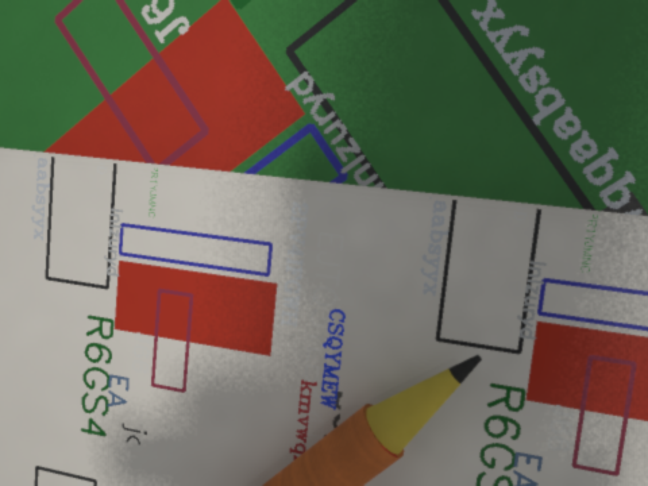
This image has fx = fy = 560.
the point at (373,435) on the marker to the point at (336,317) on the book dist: 0.031 m.
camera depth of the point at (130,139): 0.171 m.
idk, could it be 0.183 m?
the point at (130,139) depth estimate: 0.171 m.
